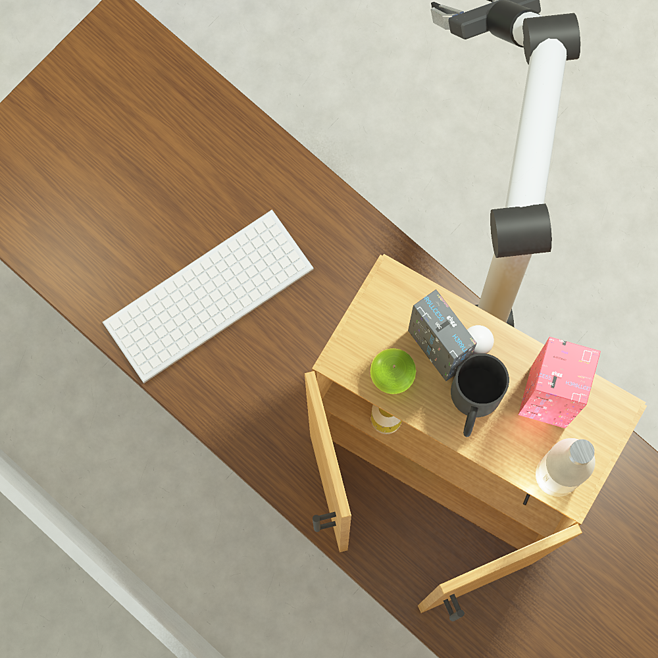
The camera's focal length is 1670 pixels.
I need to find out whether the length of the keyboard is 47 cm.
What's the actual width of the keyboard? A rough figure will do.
Just about 13 cm.
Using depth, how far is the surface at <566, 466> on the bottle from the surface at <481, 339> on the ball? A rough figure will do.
~25 cm
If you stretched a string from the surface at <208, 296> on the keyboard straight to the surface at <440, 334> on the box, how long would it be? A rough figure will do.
Straight line: 85 cm.
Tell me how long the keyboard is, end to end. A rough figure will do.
Somewhere around 36 cm.
